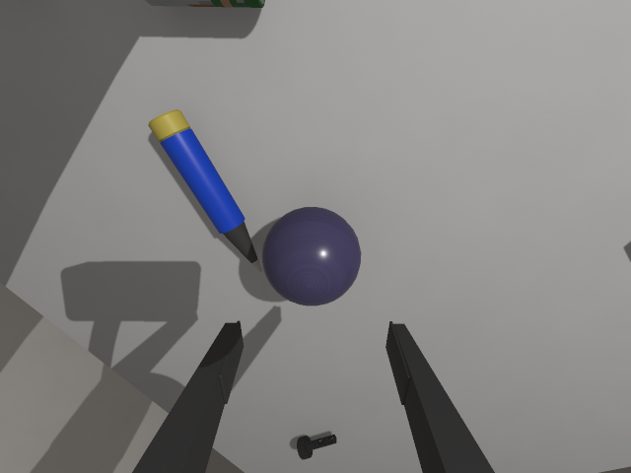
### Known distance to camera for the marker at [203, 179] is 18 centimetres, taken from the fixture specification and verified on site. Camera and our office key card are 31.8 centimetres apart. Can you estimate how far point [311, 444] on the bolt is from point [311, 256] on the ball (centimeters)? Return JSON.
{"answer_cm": 28.8}

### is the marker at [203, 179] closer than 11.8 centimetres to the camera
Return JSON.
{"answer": false}

